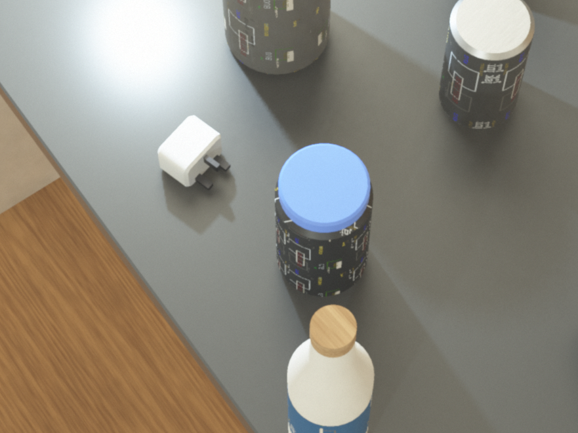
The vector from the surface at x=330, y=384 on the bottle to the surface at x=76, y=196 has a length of 36.3 cm.
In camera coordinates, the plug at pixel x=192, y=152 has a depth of 131.9 cm.
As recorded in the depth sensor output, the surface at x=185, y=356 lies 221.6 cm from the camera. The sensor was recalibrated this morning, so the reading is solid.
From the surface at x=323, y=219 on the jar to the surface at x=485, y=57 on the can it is 19.1 cm.
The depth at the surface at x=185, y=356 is 221.6 cm.
